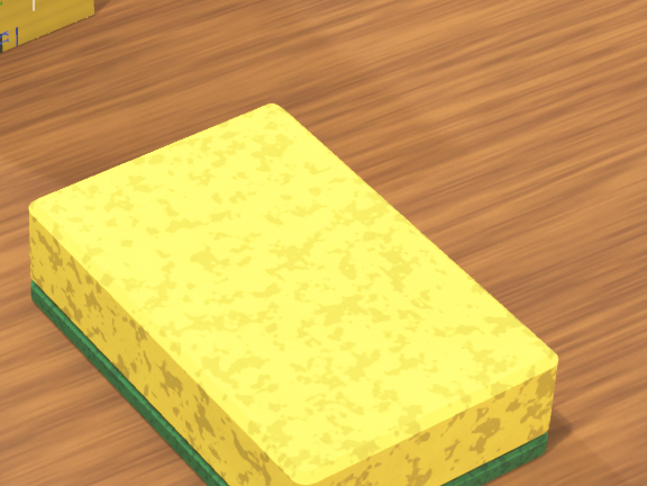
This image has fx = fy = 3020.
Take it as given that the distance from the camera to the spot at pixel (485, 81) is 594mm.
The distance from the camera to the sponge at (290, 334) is 502mm.
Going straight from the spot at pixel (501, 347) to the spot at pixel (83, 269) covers 73mm.
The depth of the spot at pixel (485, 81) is 594mm.
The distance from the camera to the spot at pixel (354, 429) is 486mm.
